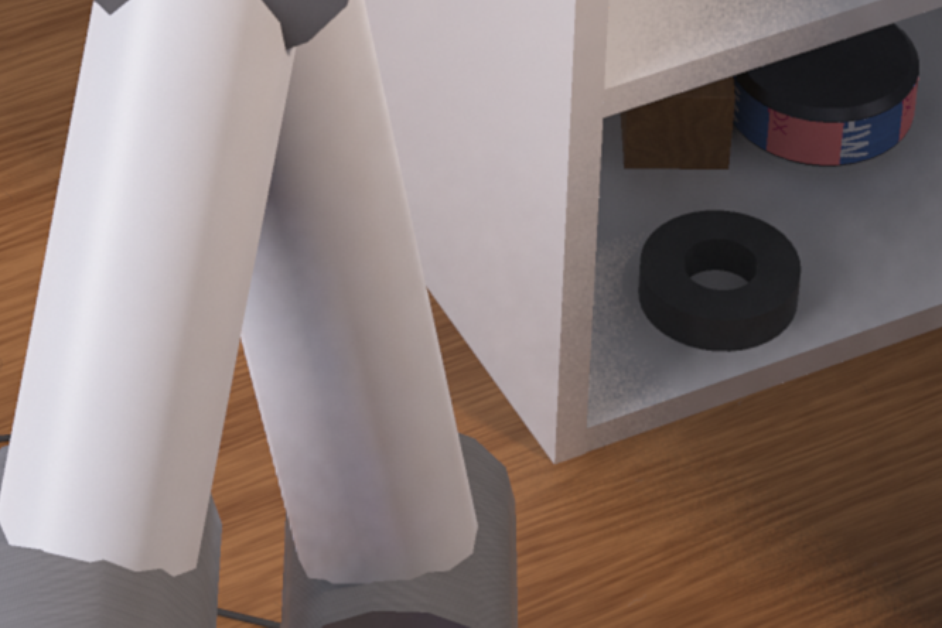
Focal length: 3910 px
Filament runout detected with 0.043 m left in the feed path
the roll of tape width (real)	0.07 m.
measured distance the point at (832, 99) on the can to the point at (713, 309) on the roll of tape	0.13 m.
